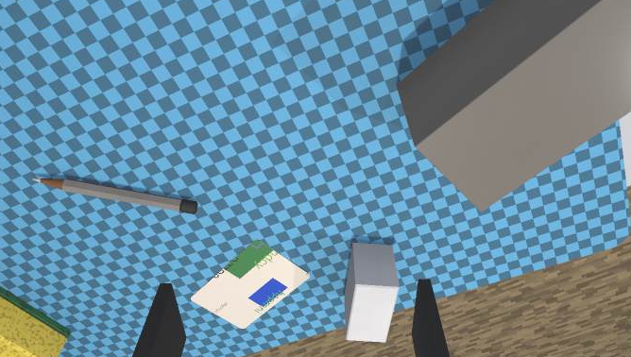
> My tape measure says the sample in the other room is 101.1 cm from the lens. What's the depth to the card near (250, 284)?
37.8 cm
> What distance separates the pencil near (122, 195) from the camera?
32.5 cm
